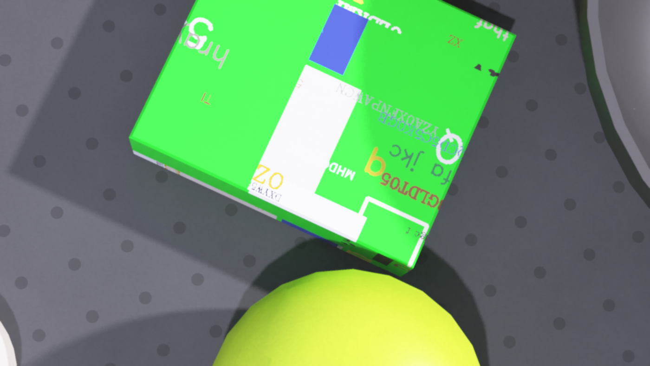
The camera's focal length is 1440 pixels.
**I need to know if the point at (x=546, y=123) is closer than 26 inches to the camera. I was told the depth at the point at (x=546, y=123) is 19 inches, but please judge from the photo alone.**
yes

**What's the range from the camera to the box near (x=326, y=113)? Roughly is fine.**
It's 17 inches away.

